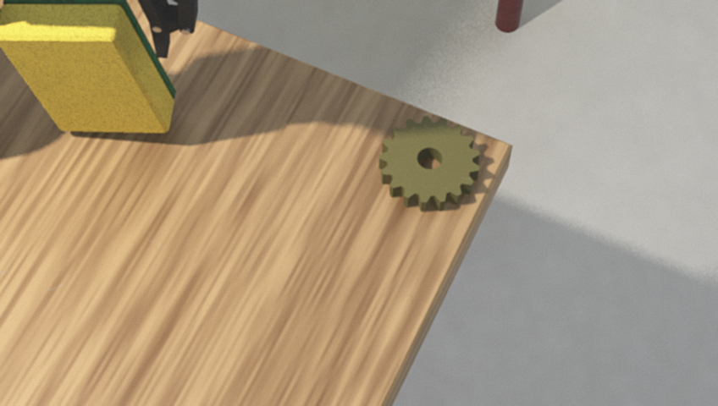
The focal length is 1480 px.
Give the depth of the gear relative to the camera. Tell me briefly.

Depth: 862 millimetres.

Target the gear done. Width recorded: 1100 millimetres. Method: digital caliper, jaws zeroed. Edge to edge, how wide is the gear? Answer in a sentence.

1100 millimetres can't be right. It looks like about 58 millimetres.

